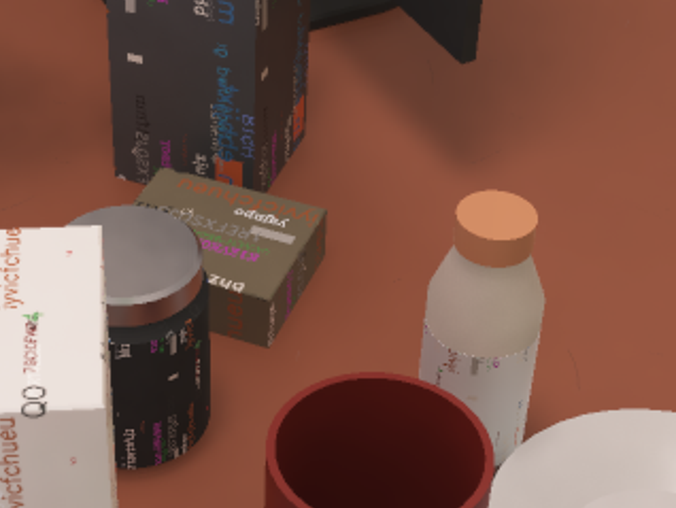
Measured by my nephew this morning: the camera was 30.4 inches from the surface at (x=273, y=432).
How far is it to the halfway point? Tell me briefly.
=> It works out to 15.2 inches.
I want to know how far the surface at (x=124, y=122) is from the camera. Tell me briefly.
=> The camera sees the surface at (x=124, y=122) at a depth of 44.8 inches.
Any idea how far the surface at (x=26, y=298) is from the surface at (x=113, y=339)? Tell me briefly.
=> Measured point to point, the surface at (x=26, y=298) and the surface at (x=113, y=339) are 10 inches apart.
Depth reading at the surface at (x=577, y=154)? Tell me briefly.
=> Along the camera's viewing axis, the surface at (x=577, y=154) is 47.9 inches out.
